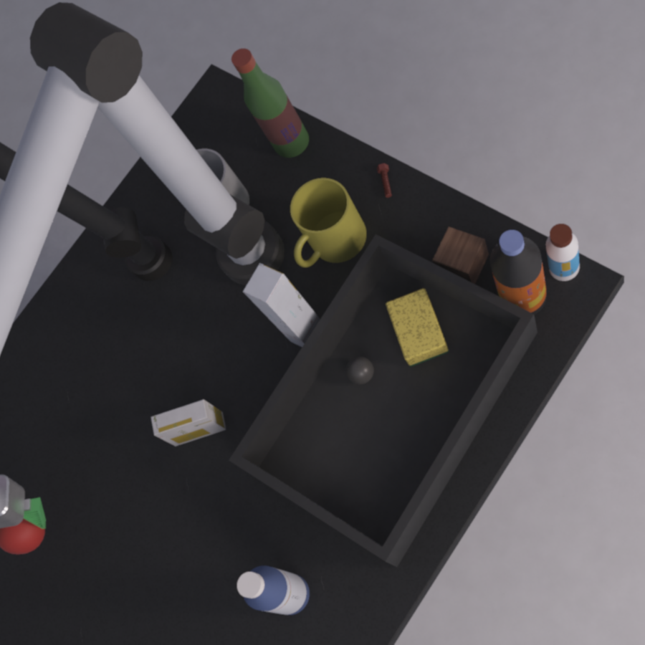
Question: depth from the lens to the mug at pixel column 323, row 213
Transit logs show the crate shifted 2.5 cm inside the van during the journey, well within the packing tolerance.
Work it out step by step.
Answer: True span ≈ 9.9 cm
Edge pixels: (295, 224), (361, 218)
Span in pixels = √((361 − 295)² + (224 − 218)²) = 66 px
Focal length ≈ 950 px
Distance = focal length × true span ÷ span in pixels = 950 × 9.9 ÷ 66 = 142.5 cm
